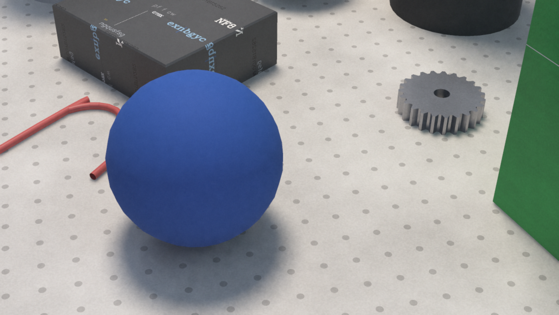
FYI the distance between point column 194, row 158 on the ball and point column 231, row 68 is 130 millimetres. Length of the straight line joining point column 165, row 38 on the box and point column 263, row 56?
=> 54 millimetres.
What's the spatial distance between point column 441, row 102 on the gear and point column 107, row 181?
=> 152 millimetres.
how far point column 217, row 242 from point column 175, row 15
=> 144 millimetres.
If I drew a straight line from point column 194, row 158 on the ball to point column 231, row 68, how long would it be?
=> 130 millimetres.
